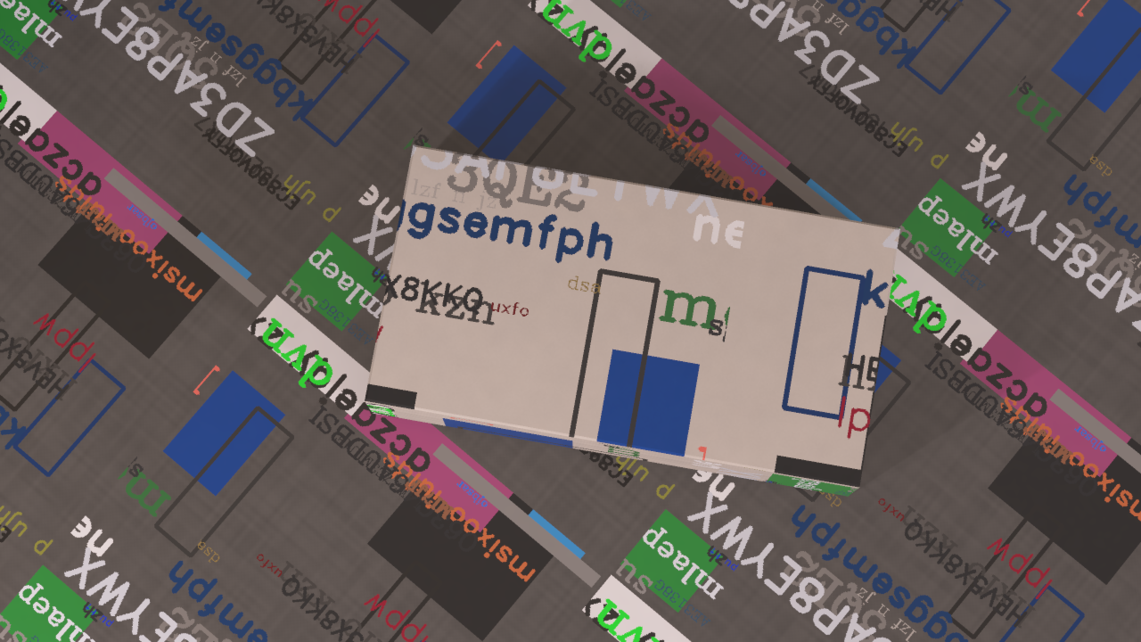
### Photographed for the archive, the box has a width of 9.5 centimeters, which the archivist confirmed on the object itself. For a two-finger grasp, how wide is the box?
9.5 centimeters

